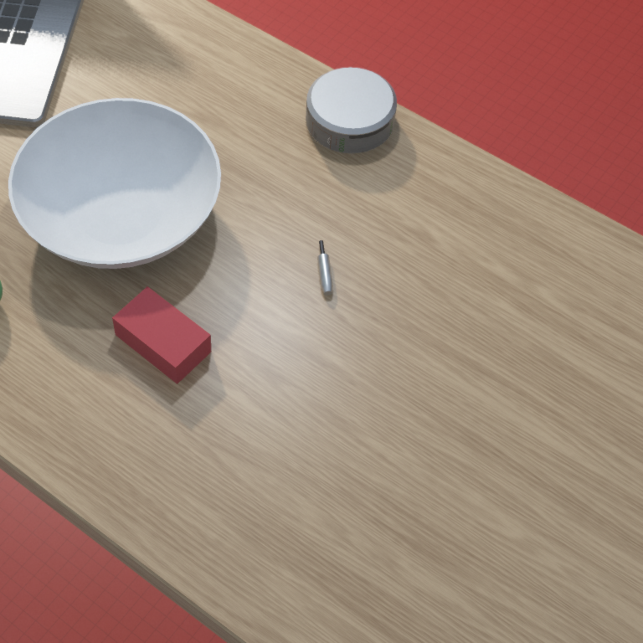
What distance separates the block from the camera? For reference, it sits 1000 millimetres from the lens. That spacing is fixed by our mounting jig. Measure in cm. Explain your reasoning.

Depth ≈ 100.0 cm (from the question)
Answer: 100.0 cm
